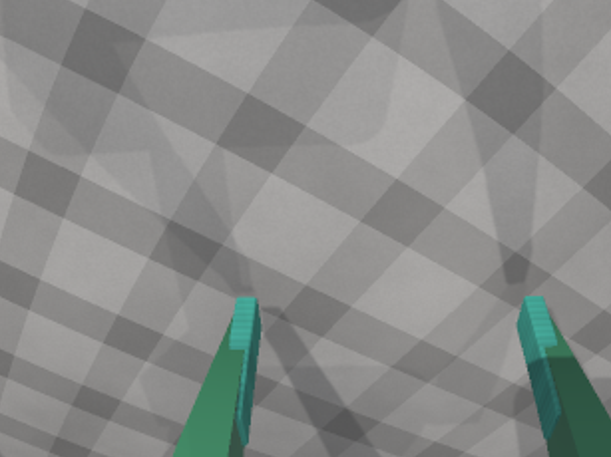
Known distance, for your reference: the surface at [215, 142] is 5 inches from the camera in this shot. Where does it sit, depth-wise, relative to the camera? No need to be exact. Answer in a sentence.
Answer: The camera is separated from the surface at [215, 142] by 5 inches.
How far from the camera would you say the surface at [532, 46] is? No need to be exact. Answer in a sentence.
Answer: Relative to the camera, the surface at [532, 46] sits at a depth of 4 inches.
